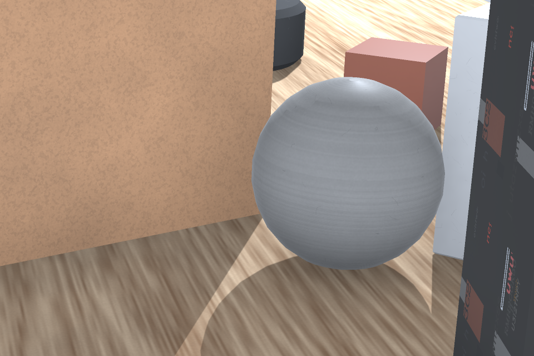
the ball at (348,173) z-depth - 15.9 inches
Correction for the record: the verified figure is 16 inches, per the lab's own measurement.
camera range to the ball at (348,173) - 16 inches
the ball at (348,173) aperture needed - 2.6 inches
